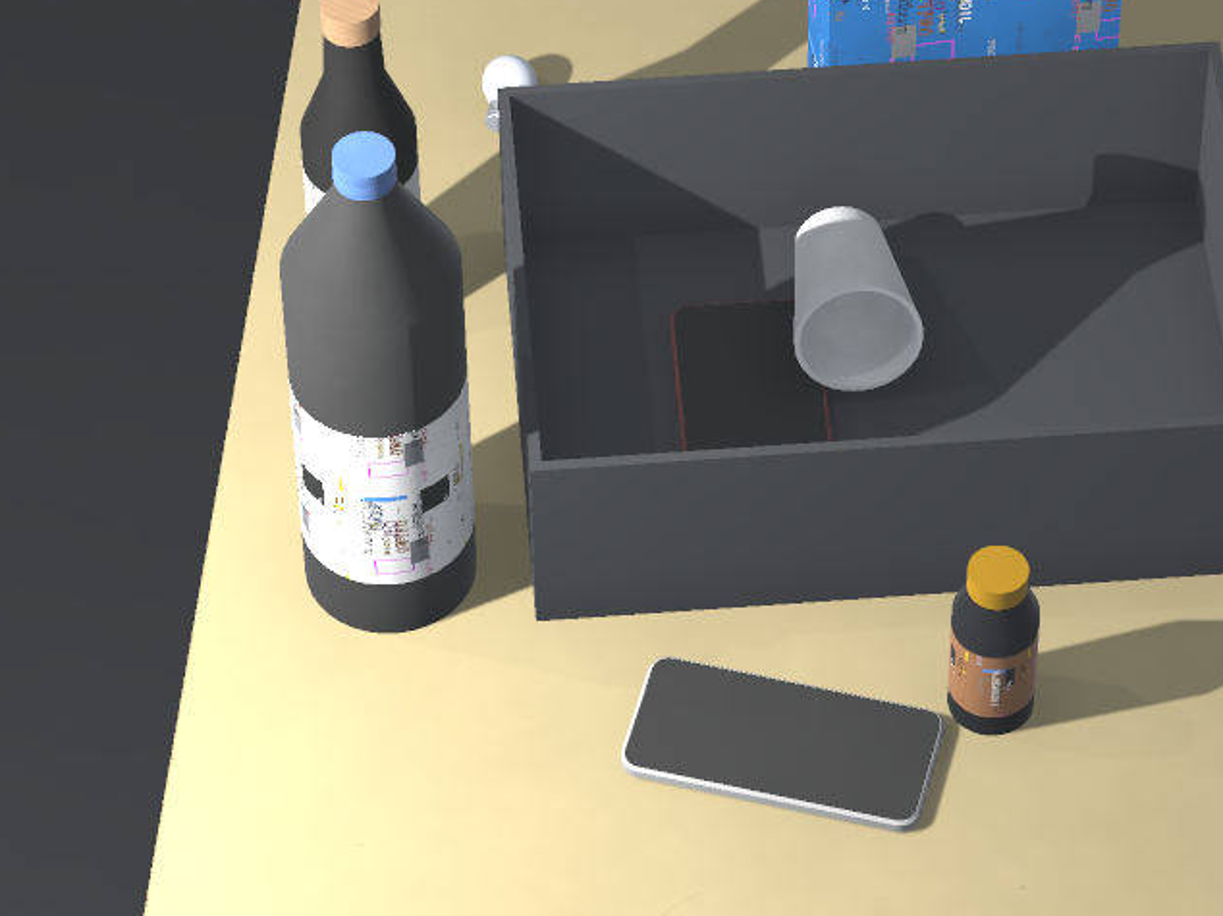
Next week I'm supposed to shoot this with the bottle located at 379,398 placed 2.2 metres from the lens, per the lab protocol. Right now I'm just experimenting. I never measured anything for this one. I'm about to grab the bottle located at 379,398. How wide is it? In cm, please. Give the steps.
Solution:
Distance ≈ 279.6 cm
Edges: (289, 387), (466, 378)
Apparent size = √((466 - 289)² + (387 - 378)²) = 177 px
Focal length ≈ 5750 px
True size = distance · apparent size / focal length = 279.6 · 177 / 5750 = 8.6 cm
